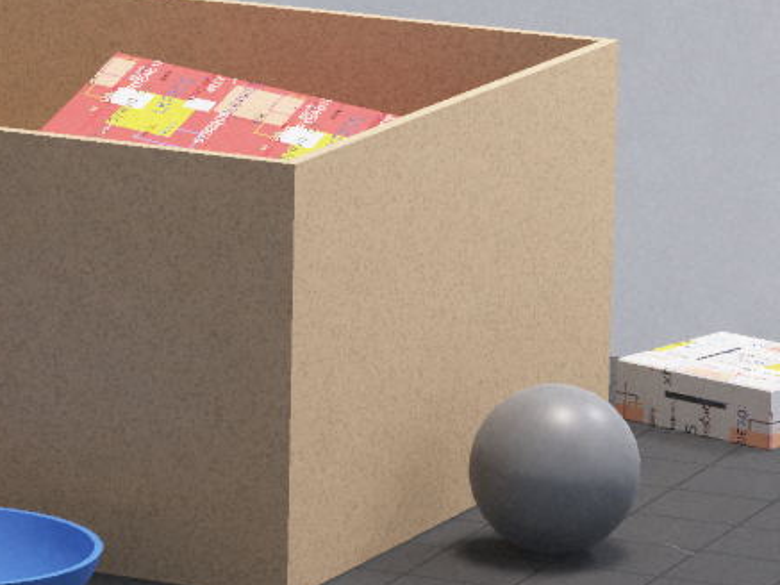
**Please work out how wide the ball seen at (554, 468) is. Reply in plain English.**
0.06 m wide.

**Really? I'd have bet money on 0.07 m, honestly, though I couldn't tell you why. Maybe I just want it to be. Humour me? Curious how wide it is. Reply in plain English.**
Probably around 0.06 m.

